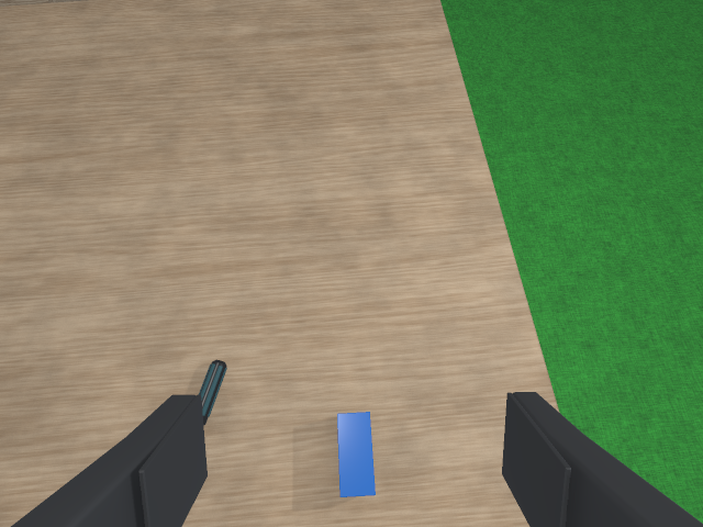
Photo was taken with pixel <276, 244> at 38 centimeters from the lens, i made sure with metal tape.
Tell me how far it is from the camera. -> 38 centimeters
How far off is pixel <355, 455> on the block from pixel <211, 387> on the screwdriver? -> 12.5 centimeters
